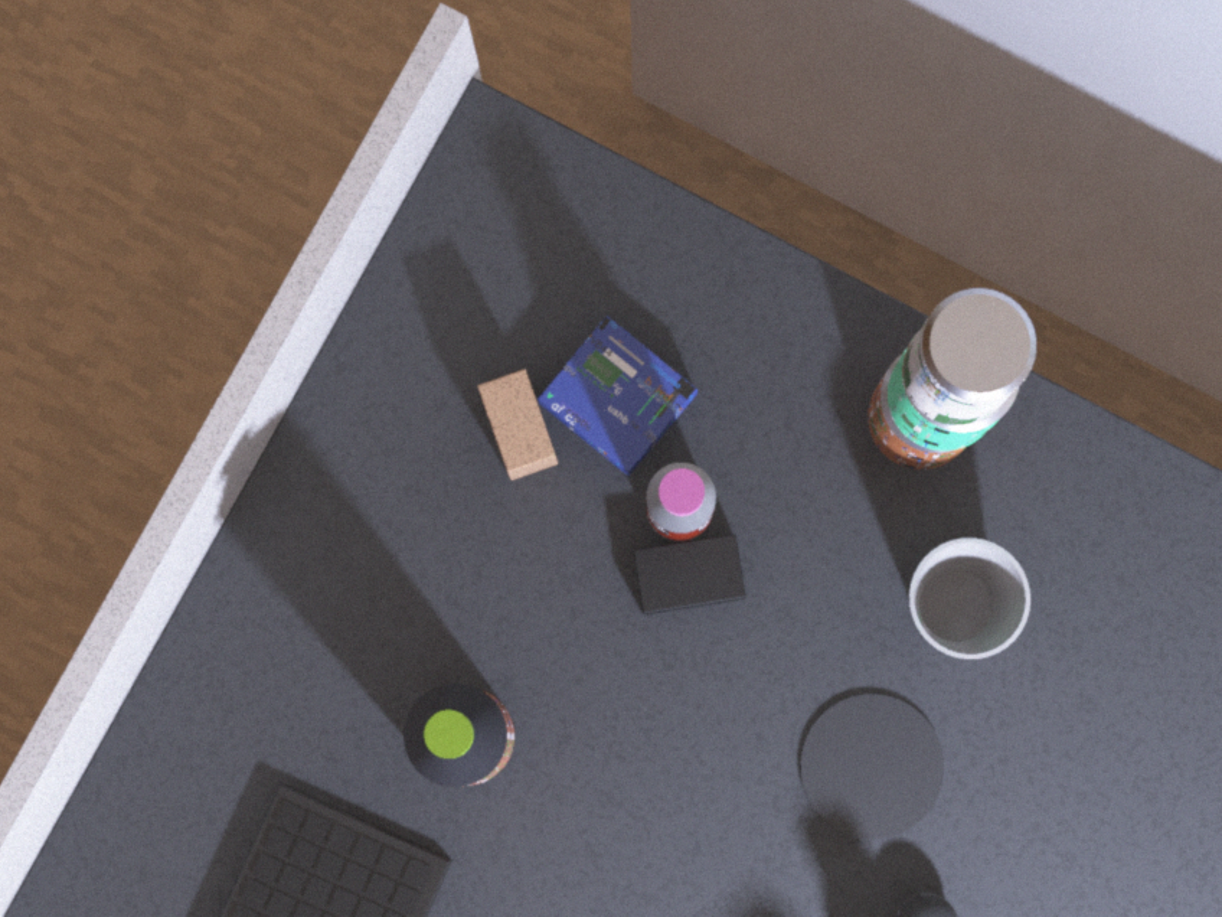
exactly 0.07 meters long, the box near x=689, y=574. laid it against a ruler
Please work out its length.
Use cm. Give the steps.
Physical size = 7.0 cm (from the question)
There's nothing to calculate: the length is 7.0 cm.
